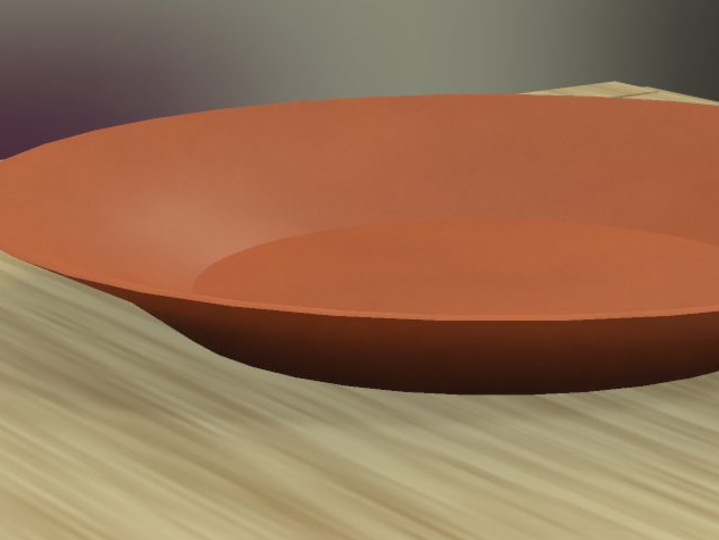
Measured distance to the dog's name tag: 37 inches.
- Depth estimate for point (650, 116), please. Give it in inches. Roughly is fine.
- Approx. 21 inches
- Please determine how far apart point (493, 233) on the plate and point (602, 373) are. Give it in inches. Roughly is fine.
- Approx. 4 inches
